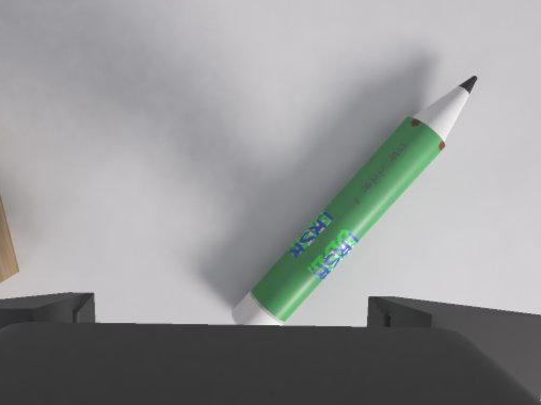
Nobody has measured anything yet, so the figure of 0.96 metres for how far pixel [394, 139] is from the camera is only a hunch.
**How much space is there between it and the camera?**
~0.17 metres

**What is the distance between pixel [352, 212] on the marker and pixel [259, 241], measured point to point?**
~0.04 metres

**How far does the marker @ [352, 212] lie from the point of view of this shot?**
~0.16 metres

